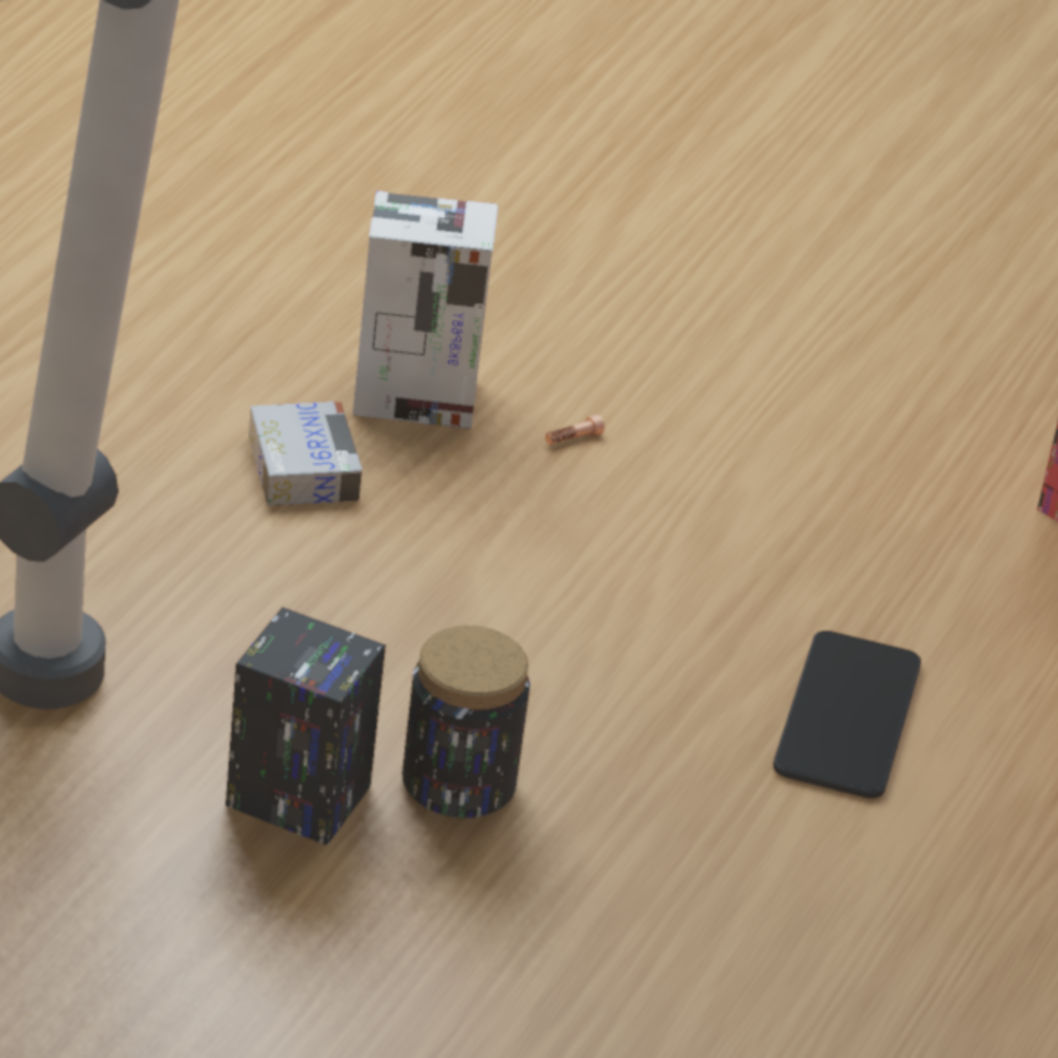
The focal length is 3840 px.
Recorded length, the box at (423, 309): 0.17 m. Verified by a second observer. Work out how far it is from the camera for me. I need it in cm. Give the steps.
Real size = 17.0 cm (your figure)
Endpoints: (410, 420), (436, 198)
Size in pixels = √((436 - 410)² + (420 - 198)²) = 224 px
Depth = focal length · real size / size in pixels = 3840 · 17.0 / 224 = 291.4 cm
